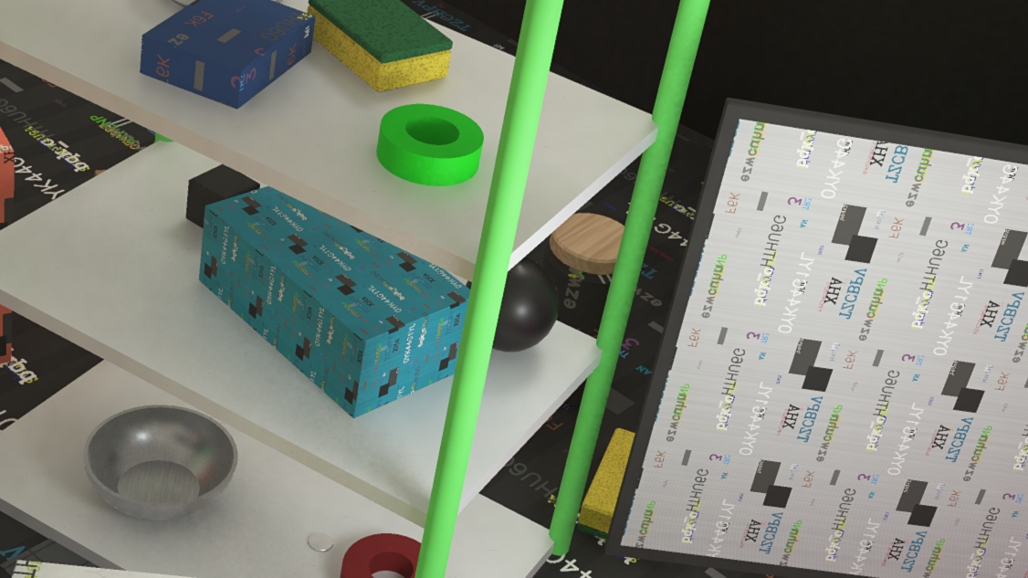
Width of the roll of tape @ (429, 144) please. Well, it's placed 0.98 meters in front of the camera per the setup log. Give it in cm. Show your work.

Depth = 98.0 cm (your figure)
Edge pixels: (379, 135), (480, 154)
Apparent span = √((480 - 379)² + (154 - 135)²) = 103 px
Focal length ≈ 1700 px
Real span = depth · apparent span / focal length = 98.0 · 103 / 1700 = 5.9 cm
